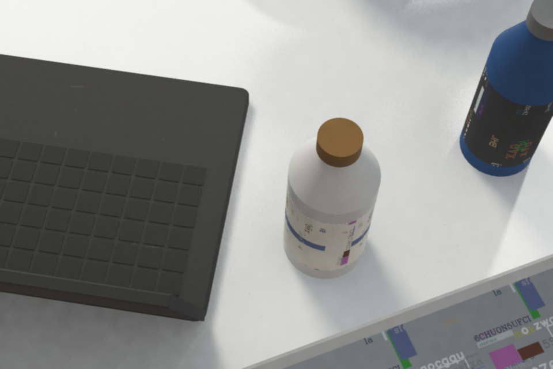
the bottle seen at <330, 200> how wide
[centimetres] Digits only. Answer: 6
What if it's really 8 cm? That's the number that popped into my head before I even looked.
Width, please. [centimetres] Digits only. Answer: 6
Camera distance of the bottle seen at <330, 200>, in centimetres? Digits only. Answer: 63
